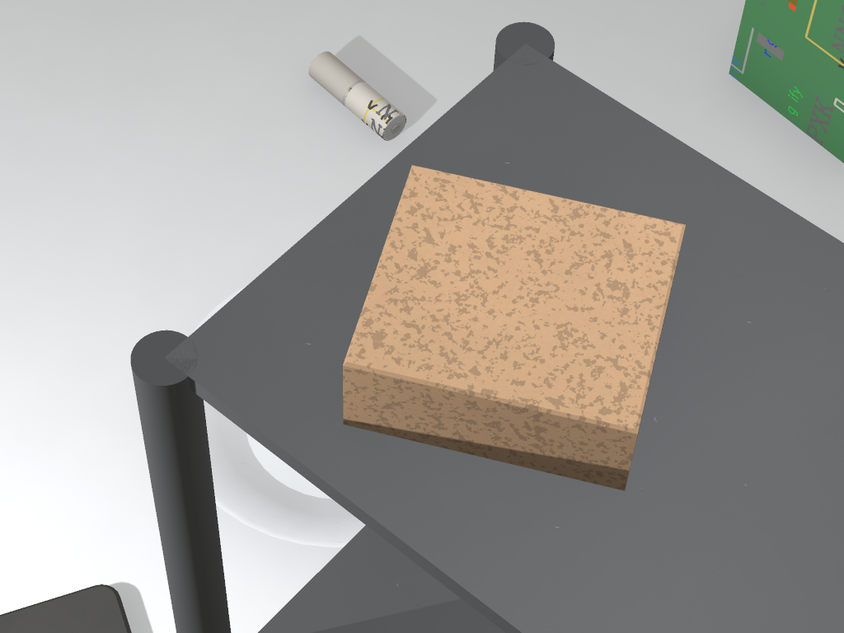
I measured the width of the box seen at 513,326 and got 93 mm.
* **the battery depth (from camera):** 1363 mm
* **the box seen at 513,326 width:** 93 mm
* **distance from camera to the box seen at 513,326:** 608 mm
